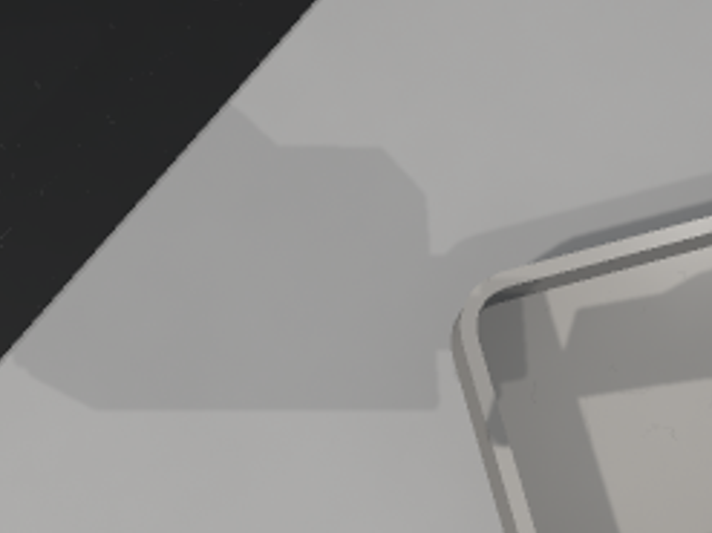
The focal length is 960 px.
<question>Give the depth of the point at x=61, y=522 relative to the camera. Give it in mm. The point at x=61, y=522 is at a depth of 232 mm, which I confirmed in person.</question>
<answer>It's 232 mm away.</answer>
